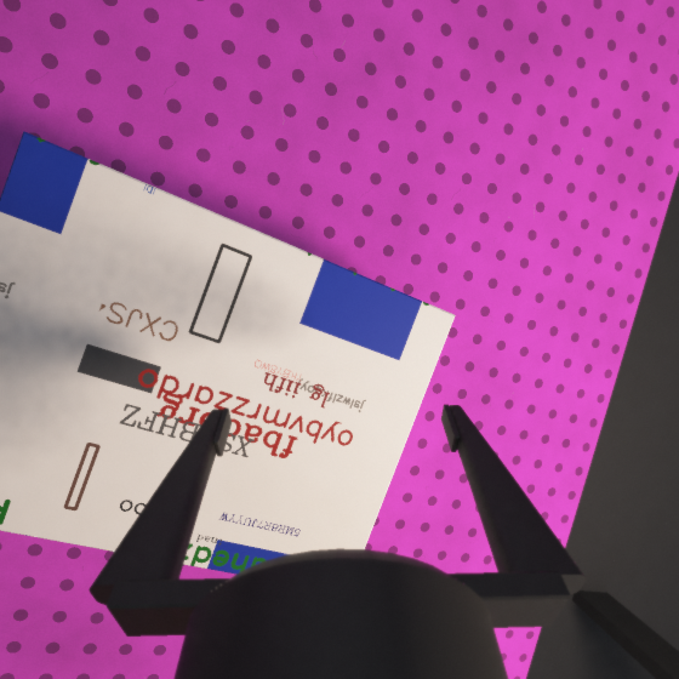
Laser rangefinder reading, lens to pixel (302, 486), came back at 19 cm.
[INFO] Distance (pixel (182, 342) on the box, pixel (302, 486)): 8.6 cm
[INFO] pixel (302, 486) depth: 19 cm
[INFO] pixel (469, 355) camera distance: 27.2 cm
